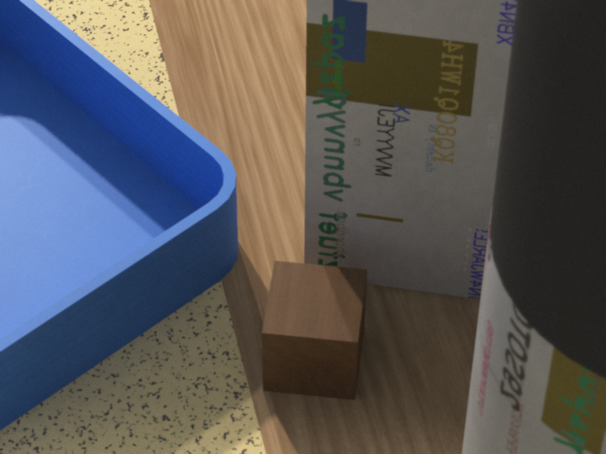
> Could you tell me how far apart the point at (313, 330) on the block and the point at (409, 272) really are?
5.4 cm
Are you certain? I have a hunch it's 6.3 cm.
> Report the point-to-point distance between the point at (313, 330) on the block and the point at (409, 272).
5.4 cm
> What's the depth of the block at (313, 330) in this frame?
54.7 cm
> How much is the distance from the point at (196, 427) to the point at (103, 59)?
13.5 cm
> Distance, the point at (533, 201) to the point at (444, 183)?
19.1 cm
